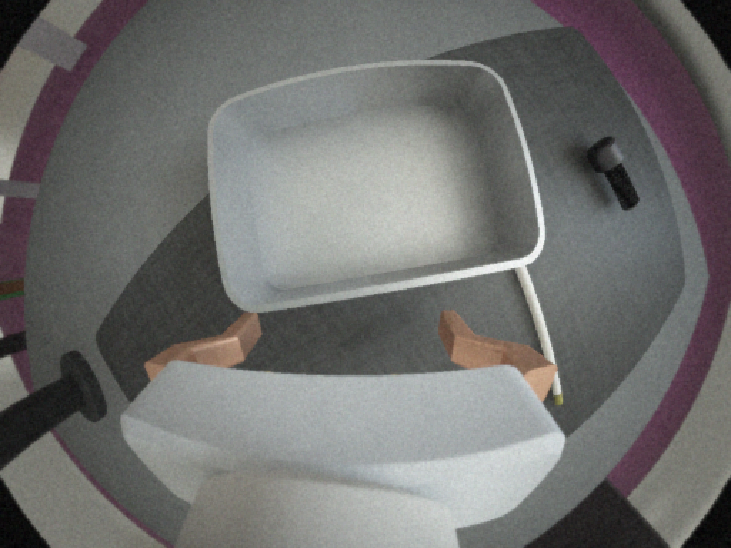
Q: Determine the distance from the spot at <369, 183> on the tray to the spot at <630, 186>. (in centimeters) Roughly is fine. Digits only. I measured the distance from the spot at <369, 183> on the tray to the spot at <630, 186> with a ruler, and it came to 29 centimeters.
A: 29
